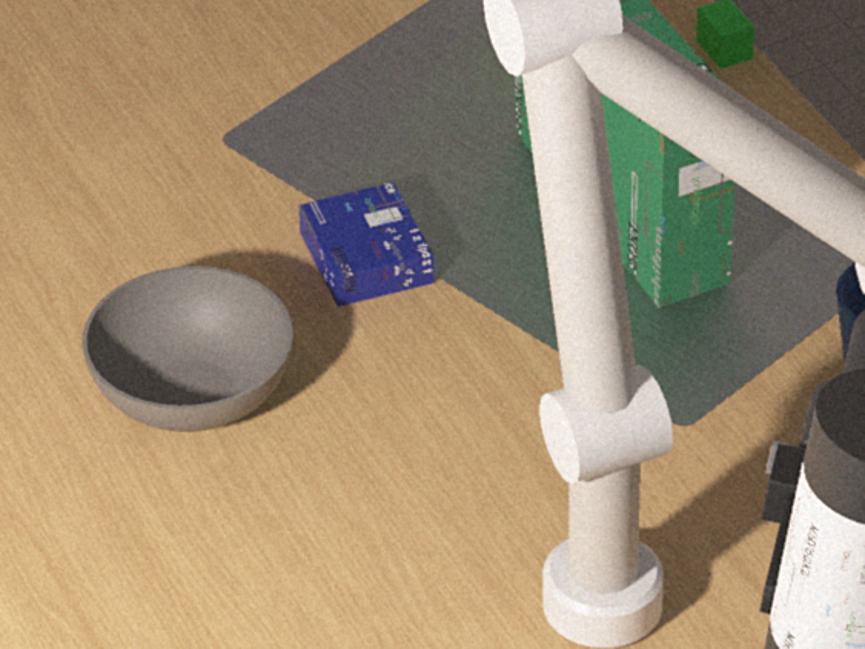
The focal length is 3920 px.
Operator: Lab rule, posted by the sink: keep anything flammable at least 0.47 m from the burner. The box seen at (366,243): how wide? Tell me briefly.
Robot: In reality, the box seen at (366,243) is 0.08 m wide.
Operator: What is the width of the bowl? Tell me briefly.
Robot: Measured across, the bowl comes to 0.14 m.
